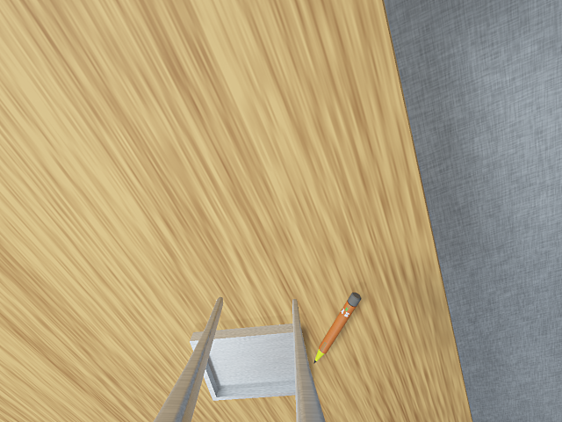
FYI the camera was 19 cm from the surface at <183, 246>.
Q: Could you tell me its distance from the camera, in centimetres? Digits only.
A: 19
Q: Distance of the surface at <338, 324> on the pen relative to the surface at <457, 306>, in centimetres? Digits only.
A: 84.1
